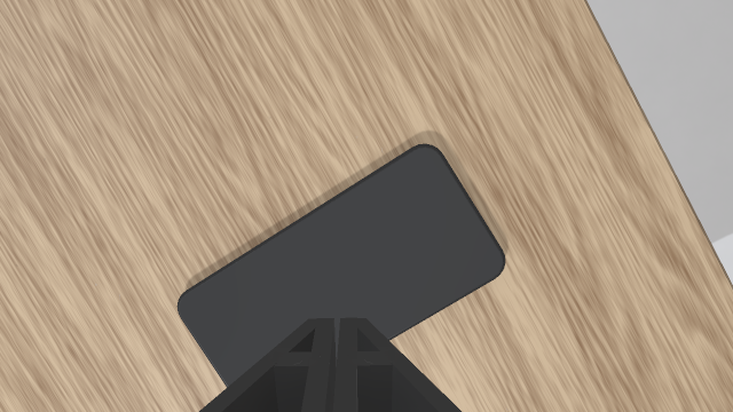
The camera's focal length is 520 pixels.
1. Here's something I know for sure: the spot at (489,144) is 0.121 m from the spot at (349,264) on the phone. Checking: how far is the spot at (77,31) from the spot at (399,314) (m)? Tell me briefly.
It comes to 0.289 m.
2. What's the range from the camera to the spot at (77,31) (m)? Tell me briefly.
That's 0.349 m.
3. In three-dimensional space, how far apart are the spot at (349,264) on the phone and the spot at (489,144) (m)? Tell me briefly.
The answer is 0.121 m.
